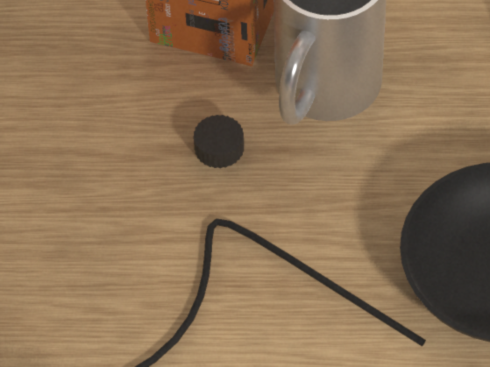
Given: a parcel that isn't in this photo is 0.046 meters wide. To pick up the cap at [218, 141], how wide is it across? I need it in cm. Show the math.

Depth ≈ 125.1 cm
Opposite edges: (194, 141), (243, 141)
Size in the image = 243 - 194 = 49 px
Focal length ≈ 2030 px
True size = depth · size in the image / focal length = 125.1 · 49 / 2030 = 3.0 cm
